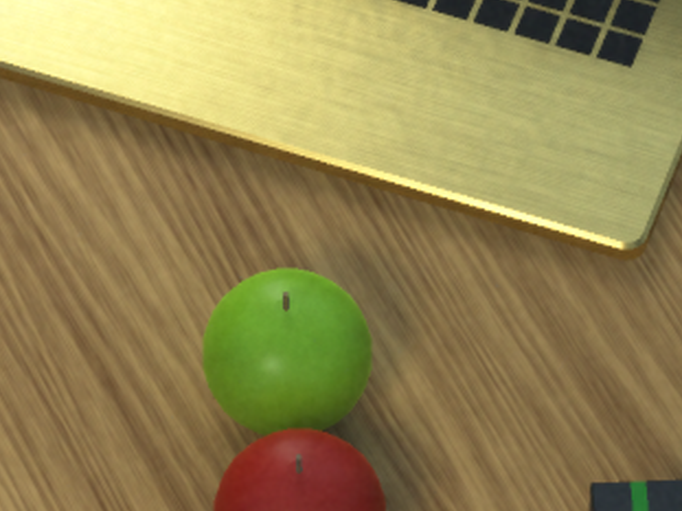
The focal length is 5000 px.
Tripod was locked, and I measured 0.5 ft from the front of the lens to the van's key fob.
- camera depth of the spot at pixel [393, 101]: 7.1 ft
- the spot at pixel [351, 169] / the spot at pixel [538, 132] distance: 0.3 ft
